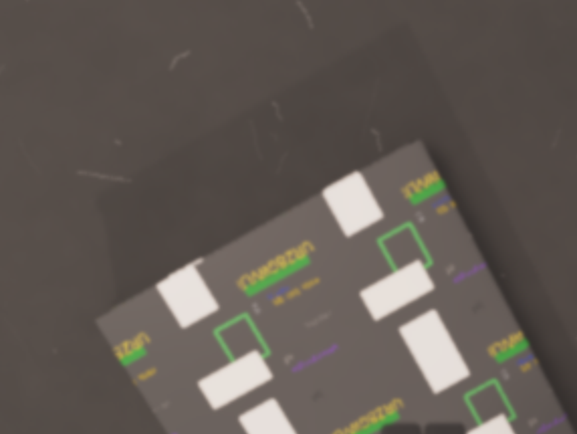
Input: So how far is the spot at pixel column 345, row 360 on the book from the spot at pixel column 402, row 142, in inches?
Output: 3.1
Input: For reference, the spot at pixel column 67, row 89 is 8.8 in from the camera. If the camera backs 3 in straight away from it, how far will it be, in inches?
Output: 11.8
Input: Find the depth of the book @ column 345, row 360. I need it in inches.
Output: 8.2
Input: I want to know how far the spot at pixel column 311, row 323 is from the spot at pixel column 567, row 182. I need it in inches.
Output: 4.1
